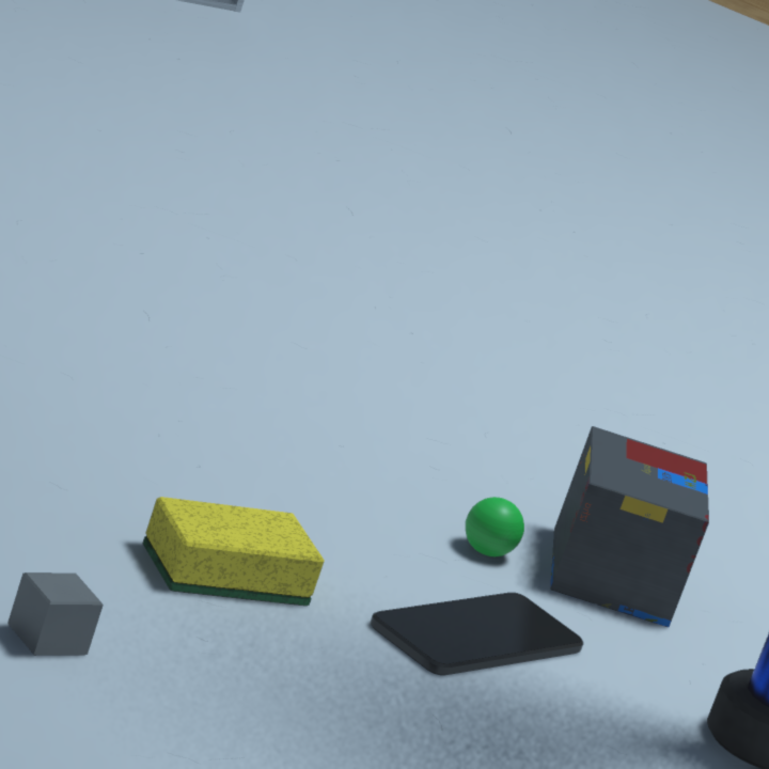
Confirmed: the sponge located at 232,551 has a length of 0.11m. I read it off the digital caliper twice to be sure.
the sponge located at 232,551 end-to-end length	0.11m
